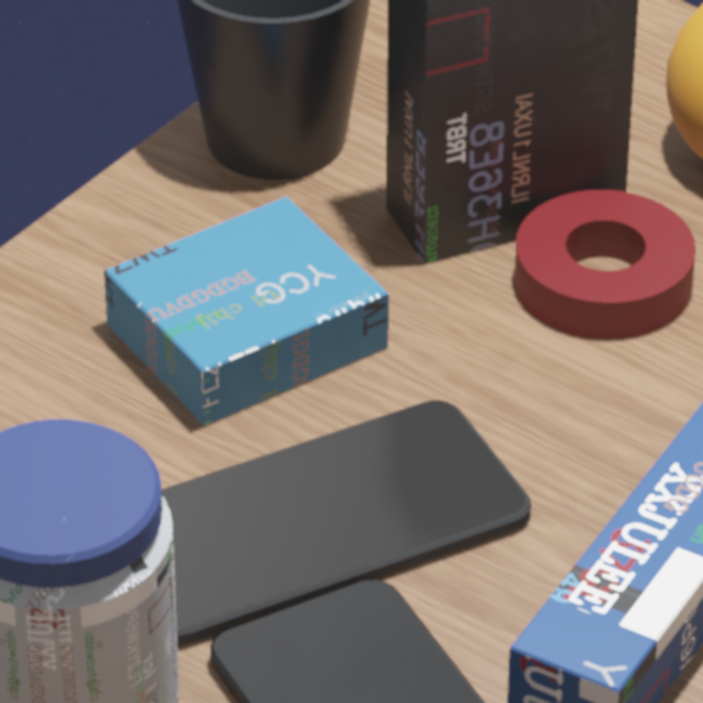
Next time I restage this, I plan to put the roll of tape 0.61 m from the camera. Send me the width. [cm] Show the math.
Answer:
Depth ≈ 152.9 cm
Edge pixels: (515, 265), (693, 265)
Span in pixels = 693 − 515 = 178 px
Focal length ≈ 3890 px
Physical span = depth × span in pixels / focal length = 152.9 × 178 / 3890 = 7.0 cm
